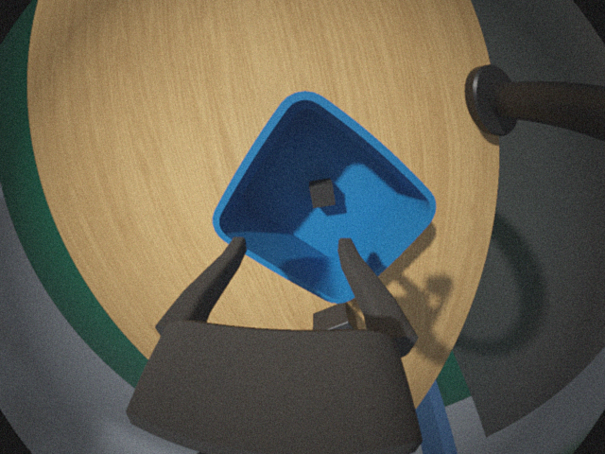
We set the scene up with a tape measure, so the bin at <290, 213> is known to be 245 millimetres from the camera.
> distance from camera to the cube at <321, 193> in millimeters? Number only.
210
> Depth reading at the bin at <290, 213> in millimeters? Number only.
245
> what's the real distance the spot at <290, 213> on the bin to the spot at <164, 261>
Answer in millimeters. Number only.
217
